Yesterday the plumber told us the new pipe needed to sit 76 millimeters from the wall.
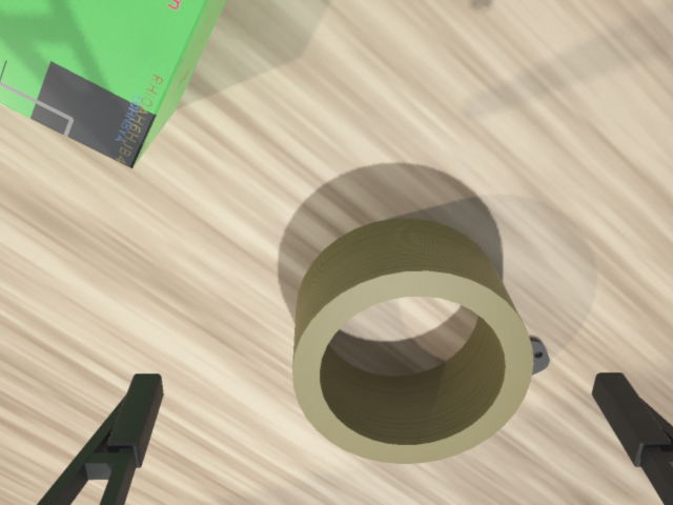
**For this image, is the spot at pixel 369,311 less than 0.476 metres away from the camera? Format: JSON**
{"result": true}

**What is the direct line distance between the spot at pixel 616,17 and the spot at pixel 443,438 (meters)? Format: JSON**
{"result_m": 0.184}

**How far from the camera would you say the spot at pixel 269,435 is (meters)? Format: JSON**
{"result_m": 0.343}

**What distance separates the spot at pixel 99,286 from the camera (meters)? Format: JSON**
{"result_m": 0.299}

